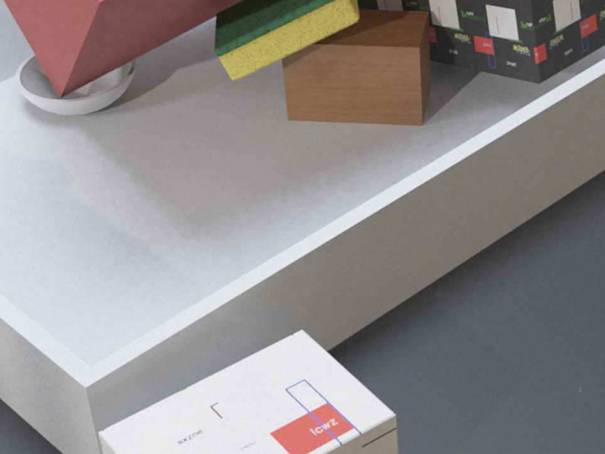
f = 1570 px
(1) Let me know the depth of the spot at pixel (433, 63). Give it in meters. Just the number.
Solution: 1.123
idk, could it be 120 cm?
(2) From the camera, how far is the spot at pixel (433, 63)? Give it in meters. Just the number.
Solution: 1.123
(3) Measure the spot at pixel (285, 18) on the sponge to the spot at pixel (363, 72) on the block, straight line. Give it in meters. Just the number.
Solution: 0.072
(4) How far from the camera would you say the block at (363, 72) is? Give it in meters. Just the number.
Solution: 1.043
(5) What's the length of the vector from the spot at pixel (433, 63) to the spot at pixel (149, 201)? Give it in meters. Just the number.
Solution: 0.243
